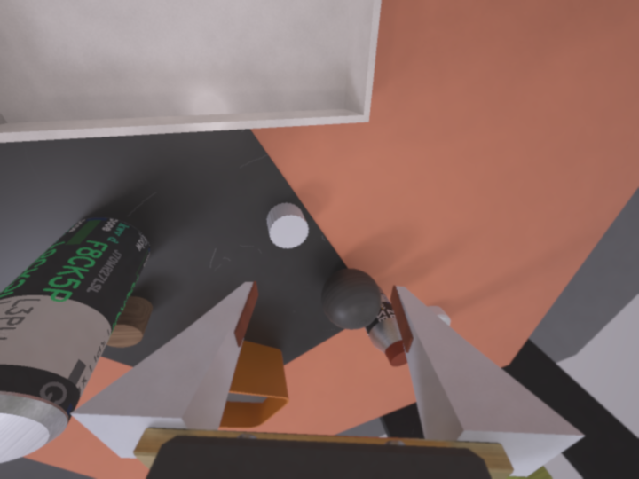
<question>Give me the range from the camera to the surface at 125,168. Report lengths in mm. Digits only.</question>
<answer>169</answer>
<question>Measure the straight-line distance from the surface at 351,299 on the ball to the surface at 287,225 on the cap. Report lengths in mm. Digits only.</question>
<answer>97</answer>
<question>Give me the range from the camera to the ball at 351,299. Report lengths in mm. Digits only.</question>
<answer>236</answer>
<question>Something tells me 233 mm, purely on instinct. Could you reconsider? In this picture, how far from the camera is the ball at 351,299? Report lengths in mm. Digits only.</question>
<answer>236</answer>
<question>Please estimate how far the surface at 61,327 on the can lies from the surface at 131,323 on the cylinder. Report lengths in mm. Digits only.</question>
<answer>110</answer>
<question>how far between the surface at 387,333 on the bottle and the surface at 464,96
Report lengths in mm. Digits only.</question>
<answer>243</answer>
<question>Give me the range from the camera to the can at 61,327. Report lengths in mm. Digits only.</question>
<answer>112</answer>
